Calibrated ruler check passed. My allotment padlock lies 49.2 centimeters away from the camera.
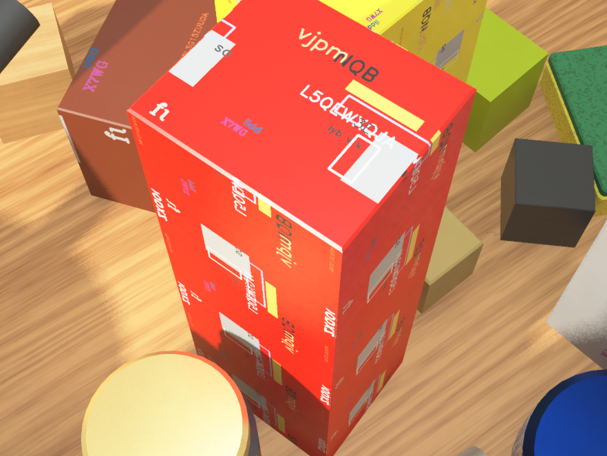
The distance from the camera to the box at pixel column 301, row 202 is 22.7 centimeters.
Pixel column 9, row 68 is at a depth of 45.9 centimeters.
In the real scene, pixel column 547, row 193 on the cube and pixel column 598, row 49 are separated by 10.8 centimeters, point to point.
